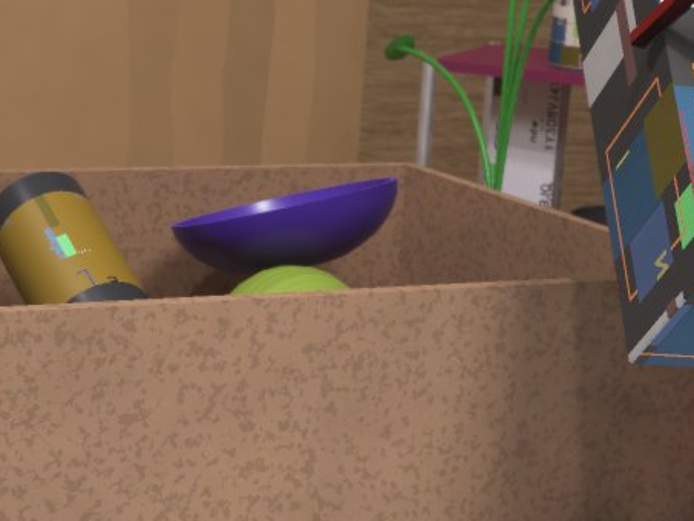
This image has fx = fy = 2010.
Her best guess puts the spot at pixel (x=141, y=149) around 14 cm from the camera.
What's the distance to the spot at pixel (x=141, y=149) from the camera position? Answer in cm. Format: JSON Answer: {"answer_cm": 134.4}
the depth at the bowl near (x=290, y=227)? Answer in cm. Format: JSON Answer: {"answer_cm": 97.3}
